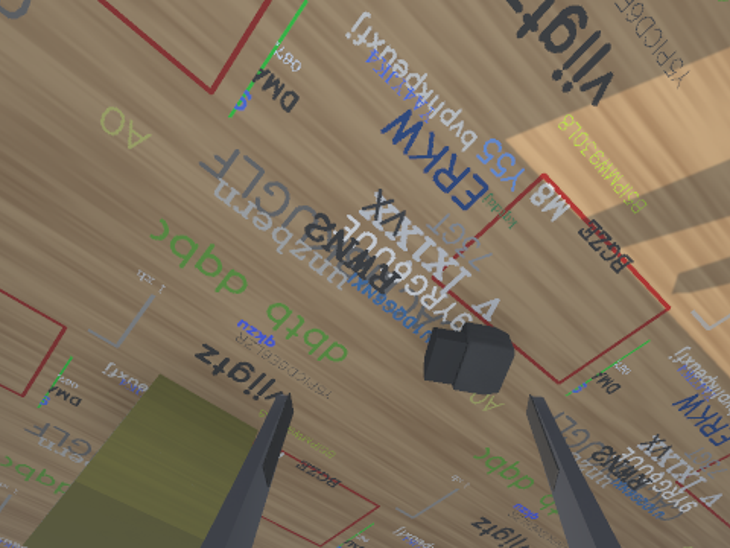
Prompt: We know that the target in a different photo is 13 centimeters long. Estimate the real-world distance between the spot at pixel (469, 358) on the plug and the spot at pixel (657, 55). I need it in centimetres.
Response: 12.6 centimetres.

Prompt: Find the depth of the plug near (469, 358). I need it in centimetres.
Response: 16.5 centimetres.

